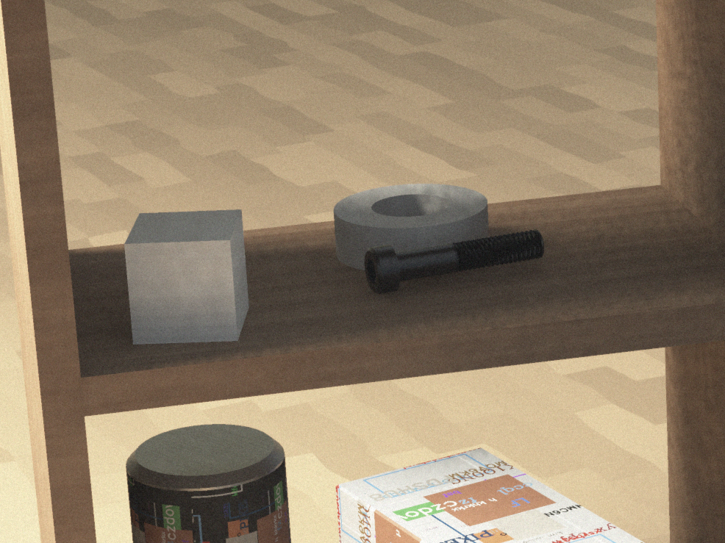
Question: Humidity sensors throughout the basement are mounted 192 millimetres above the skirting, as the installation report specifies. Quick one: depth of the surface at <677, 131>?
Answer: 1156 millimetres

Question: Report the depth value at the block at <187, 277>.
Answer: 1019 millimetres

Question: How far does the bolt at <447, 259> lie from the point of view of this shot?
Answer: 1070 millimetres

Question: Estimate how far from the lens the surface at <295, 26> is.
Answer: 2517 millimetres

